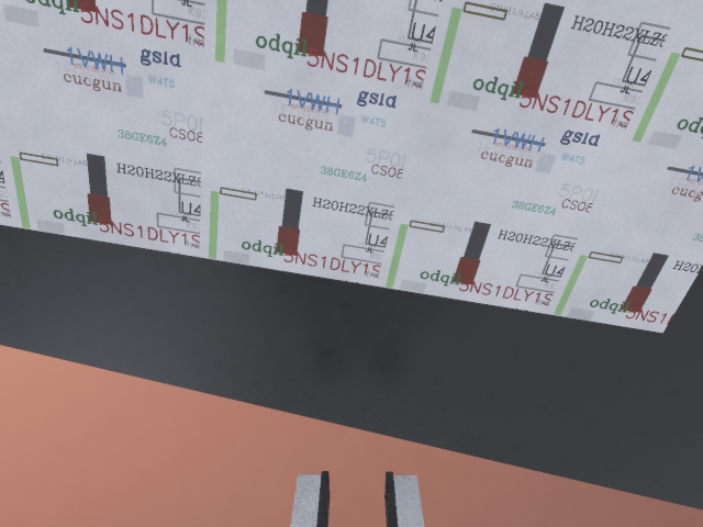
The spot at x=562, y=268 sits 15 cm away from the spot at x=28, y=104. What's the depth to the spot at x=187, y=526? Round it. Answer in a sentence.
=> It's 118 cm away.
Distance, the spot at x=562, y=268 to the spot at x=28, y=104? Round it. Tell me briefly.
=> Straight line: 15 cm.
